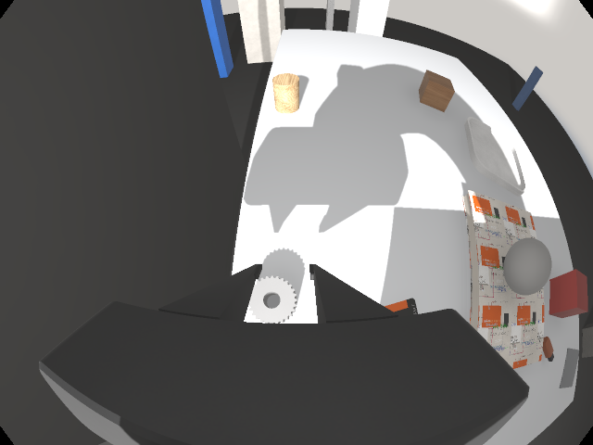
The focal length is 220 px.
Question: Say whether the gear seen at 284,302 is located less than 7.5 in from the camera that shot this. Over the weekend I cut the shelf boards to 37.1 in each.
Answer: Yes.

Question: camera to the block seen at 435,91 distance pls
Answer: It's roughly 10.1 in from the lens.

